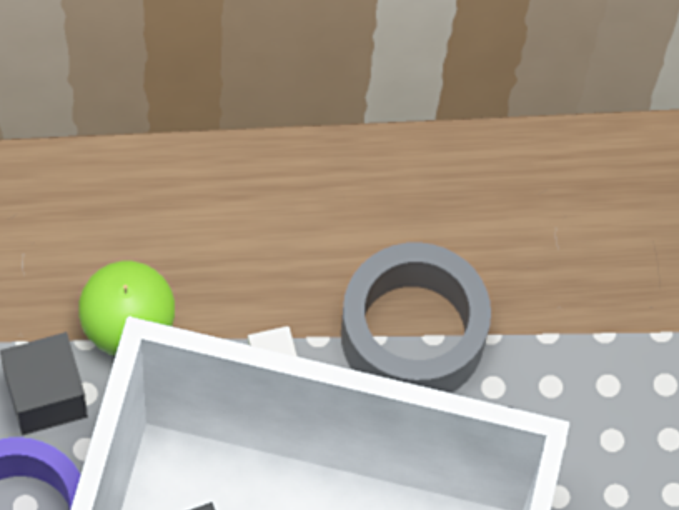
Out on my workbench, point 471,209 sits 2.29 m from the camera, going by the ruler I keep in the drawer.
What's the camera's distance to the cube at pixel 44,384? 2.16 m
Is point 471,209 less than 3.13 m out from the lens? yep
